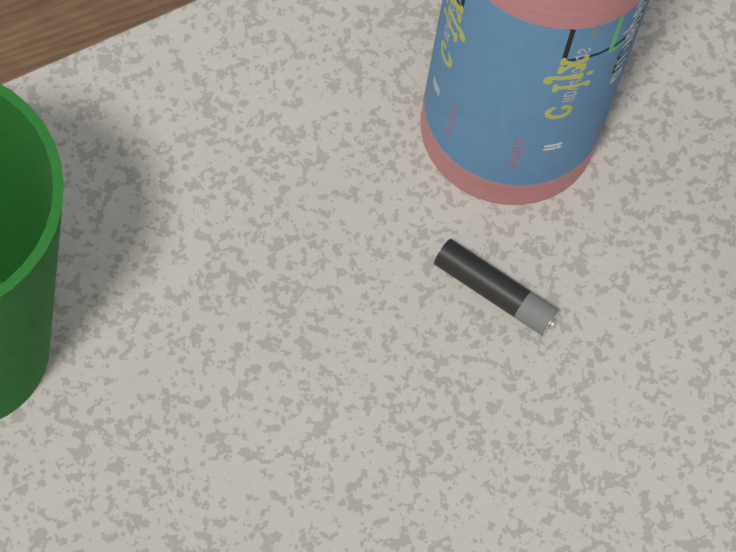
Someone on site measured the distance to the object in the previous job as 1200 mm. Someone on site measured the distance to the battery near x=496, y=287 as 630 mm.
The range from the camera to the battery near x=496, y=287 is 630 mm.
